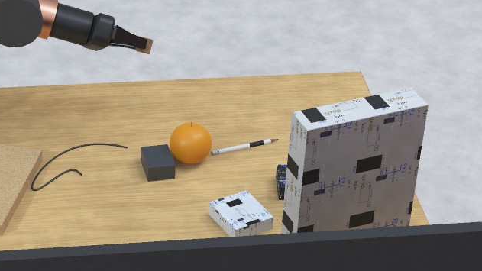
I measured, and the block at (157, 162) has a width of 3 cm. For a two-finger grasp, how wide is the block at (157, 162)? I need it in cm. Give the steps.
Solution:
Real size = 3.0 cm (from the question)
So the width is 3.0 cm.
